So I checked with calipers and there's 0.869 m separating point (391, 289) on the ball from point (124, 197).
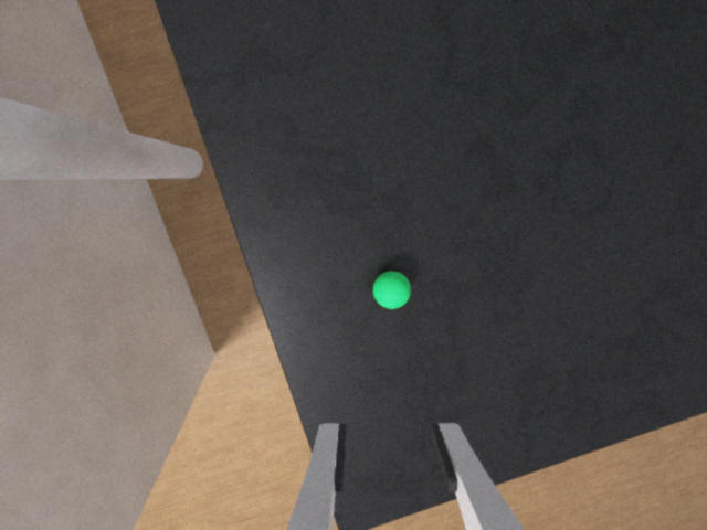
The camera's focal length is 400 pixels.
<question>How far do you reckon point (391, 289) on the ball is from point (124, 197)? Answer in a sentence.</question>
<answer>From point (391, 289) on the ball to point (124, 197) it is 0.869 m.</answer>
